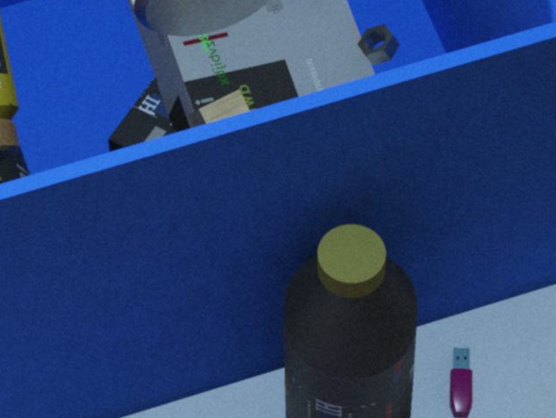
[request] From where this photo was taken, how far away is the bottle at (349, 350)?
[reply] 1.24 m
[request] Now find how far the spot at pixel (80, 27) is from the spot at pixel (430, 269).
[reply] 0.26 m
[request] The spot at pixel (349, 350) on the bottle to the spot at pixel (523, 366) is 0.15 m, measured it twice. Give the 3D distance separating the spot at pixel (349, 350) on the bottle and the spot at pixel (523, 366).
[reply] 0.15 m
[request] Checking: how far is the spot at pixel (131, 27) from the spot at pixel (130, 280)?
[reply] 0.26 m
